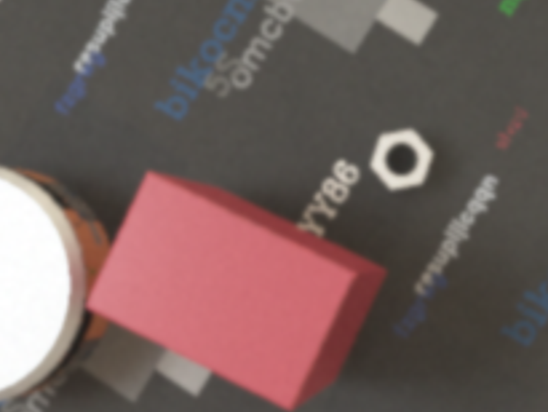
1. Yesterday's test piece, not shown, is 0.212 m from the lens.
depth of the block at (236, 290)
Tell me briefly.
I'd say 0.292 m.
